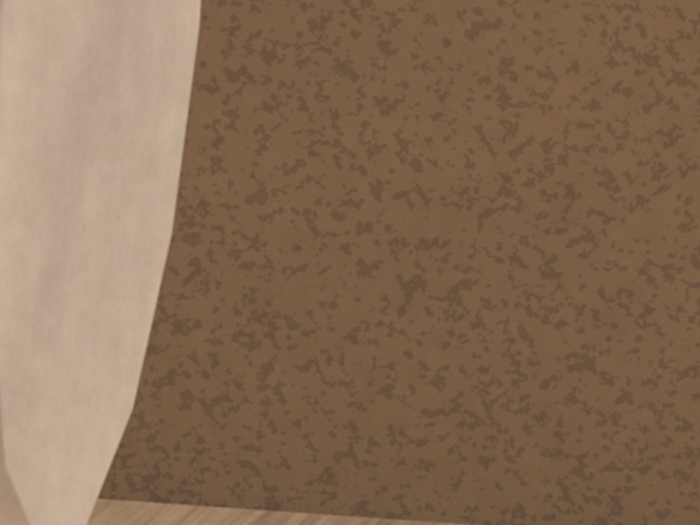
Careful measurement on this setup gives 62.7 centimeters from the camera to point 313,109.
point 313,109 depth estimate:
62.7 centimeters
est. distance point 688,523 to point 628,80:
7.8 centimeters
